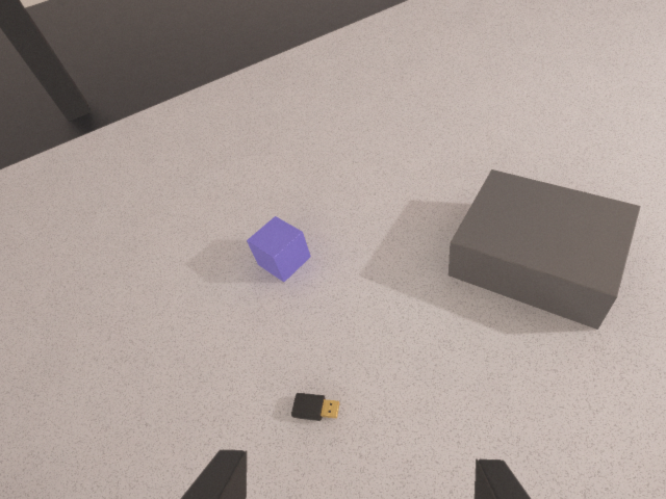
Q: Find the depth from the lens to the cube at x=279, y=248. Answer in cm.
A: 39.8 cm
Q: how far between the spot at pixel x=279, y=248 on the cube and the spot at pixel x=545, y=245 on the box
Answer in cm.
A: 22.6 cm
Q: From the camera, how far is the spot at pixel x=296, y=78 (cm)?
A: 67.4 cm
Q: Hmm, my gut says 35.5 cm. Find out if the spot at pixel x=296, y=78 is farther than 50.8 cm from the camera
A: yes
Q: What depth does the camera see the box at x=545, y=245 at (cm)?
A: 33.8 cm
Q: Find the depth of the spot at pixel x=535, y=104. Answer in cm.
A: 53.7 cm
